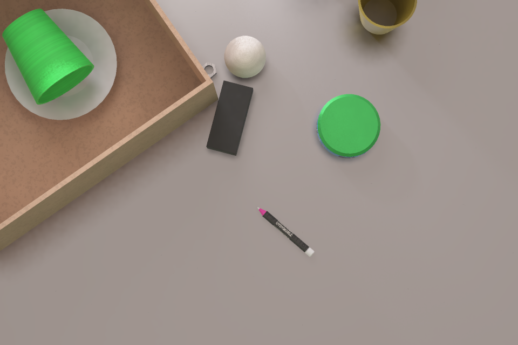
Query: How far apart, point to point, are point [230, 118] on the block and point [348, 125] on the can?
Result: 0.16 m
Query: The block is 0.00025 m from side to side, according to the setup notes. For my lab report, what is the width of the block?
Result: About 0.04 m, going by the photo. Is 0.00025 m a typo?
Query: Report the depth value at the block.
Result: 1.54 m
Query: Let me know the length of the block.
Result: 0.09 m
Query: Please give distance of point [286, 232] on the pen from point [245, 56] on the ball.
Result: 0.24 m
